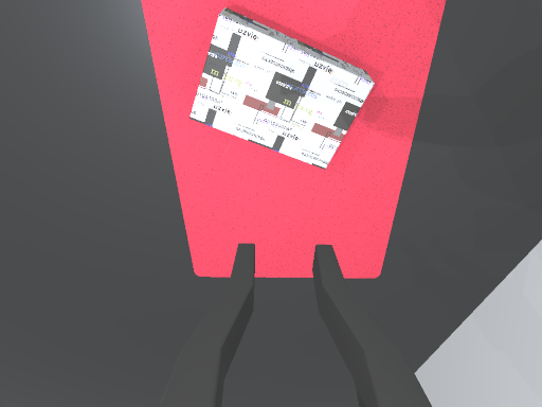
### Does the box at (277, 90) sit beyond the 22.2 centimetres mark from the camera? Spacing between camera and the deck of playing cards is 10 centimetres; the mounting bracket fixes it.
Yes.

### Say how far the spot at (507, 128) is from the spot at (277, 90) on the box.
Around 23.4 centimetres.

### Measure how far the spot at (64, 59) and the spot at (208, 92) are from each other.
Around 14.1 centimetres.

